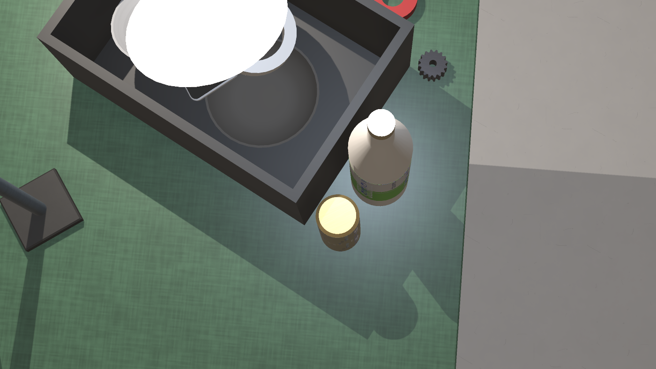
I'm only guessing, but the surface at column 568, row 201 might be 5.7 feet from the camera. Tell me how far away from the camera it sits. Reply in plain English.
The surface at column 568, row 201 sits about 7.8 feet away.
